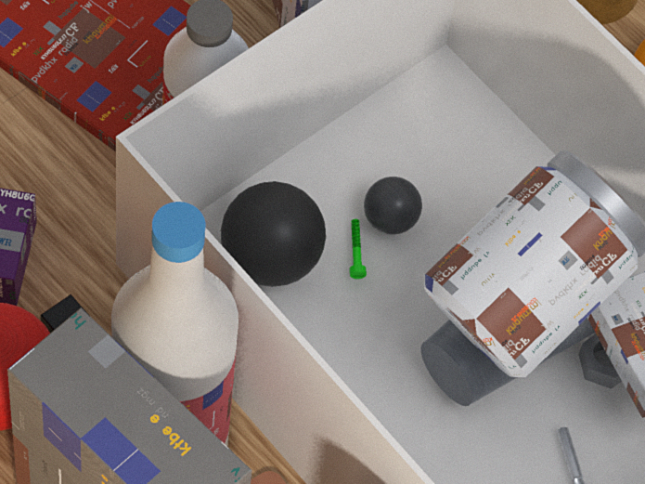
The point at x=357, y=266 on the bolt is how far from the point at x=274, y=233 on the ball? My estimate is 0.08 m.
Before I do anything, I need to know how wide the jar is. The jar: about 0.09 m.
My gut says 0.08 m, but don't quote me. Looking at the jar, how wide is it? I'd put it at 0.09 m.
